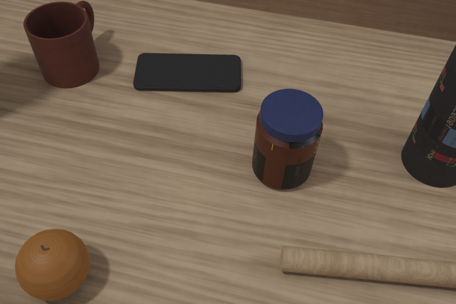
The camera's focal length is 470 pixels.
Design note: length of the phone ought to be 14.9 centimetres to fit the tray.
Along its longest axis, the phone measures 14.3 centimetres.
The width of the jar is 6.6 centimetres.
